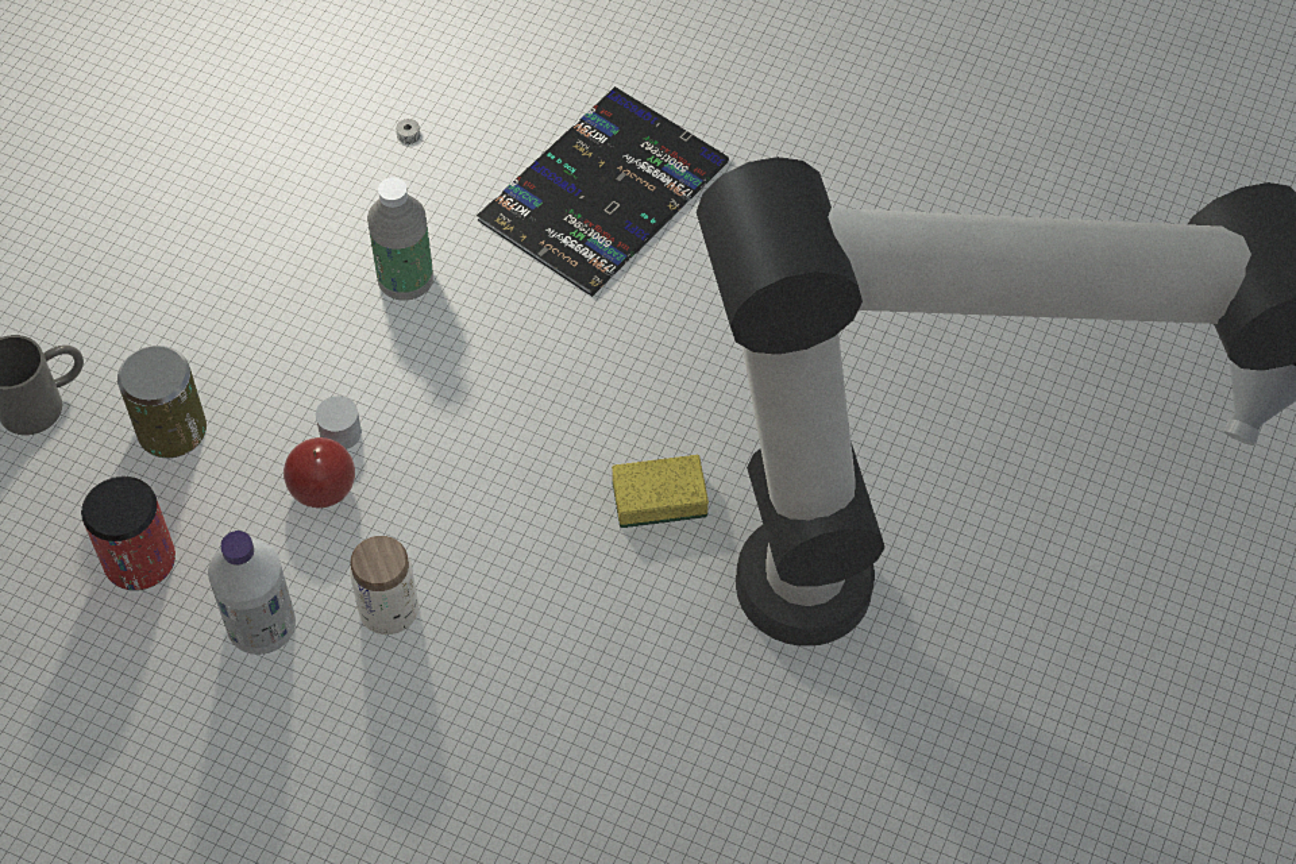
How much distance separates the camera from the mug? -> 222 cm
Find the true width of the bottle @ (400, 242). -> 6 cm
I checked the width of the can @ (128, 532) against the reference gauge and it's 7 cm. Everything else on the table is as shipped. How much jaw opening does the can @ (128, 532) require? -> 7 cm
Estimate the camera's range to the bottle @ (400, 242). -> 221 cm
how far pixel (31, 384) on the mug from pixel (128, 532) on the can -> 22 cm
